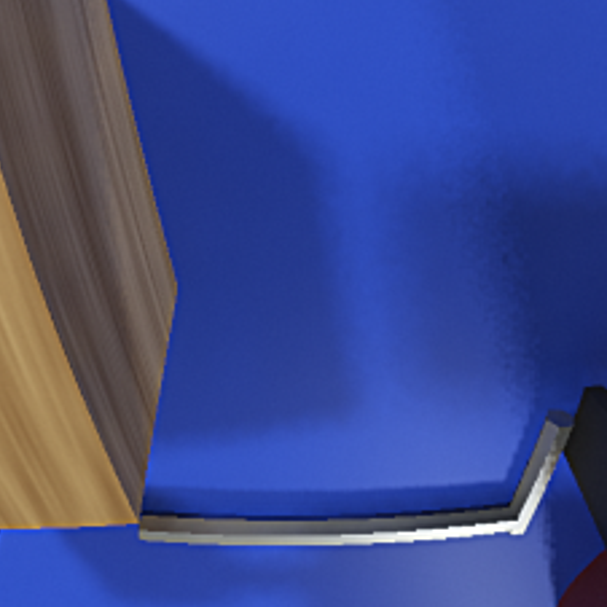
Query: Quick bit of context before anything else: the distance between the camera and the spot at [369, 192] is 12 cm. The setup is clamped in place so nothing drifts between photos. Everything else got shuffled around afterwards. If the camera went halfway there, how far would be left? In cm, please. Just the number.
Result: 6
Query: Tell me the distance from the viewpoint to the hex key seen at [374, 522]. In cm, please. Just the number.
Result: 16.3
